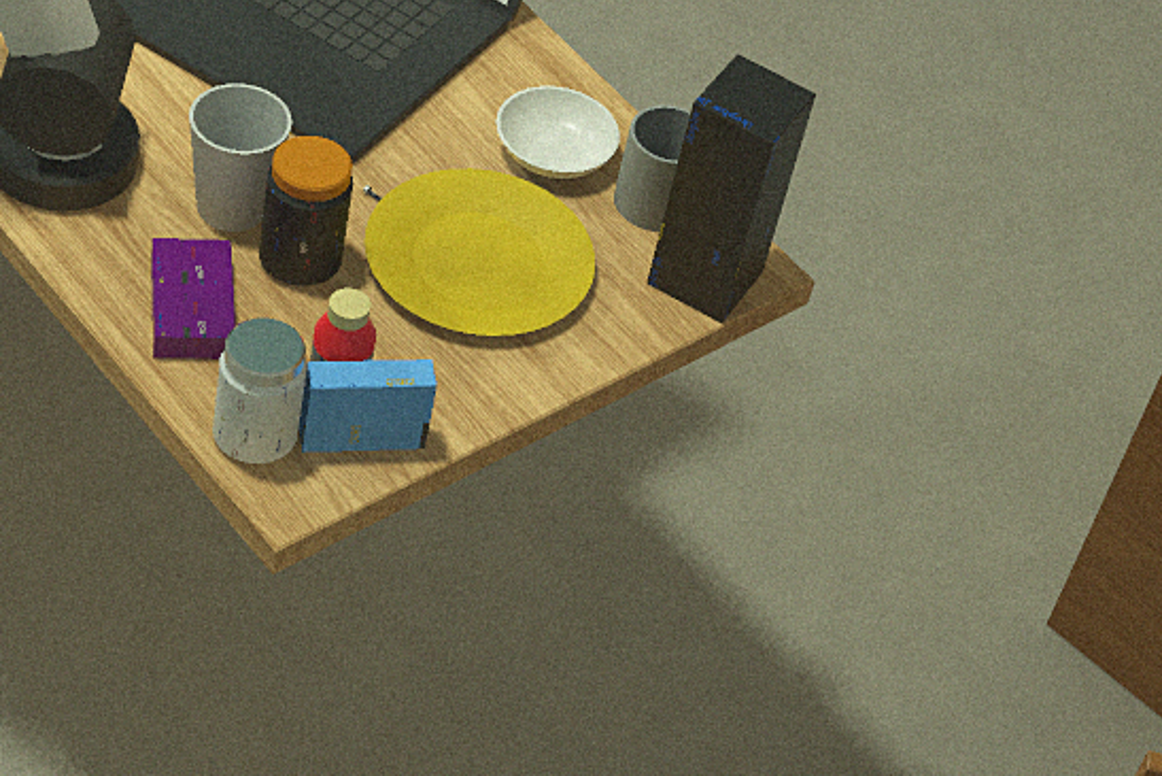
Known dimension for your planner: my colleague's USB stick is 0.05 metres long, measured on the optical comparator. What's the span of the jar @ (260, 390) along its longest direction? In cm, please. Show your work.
Distance from the camera ≈ 202.1 cm
Edge pixels: (252, 462), (268, 319)
Size in pixels = sqrt((268 - 252)^2 + (462 - 319)^2) = 144 px
Focal length ≈ 2810 px
Physical size = distance from the camera * size in pixels / focal length = 202.1 * 144 / 2810 = 10.4 cm
